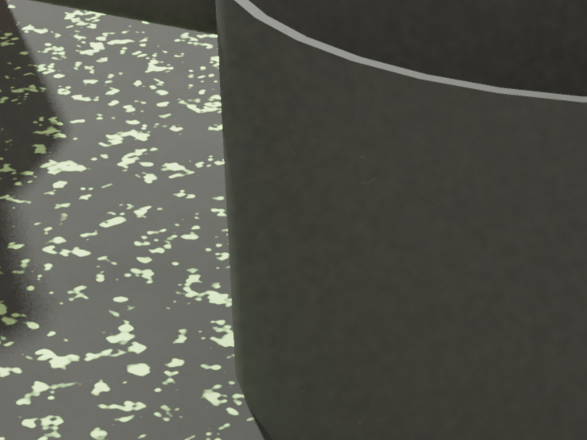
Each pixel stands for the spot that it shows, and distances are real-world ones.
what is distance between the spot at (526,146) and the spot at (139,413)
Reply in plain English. Around 15 centimetres, point to point.
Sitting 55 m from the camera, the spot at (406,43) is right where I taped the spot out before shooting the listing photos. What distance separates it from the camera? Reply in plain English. That 55 m doesn't fit this picture. I'd estimate 55.4 centimetres.
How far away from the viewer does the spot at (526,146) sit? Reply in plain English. Maybe 37.4 centimetres.
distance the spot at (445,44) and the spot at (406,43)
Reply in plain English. Around 1.4 centimetres.
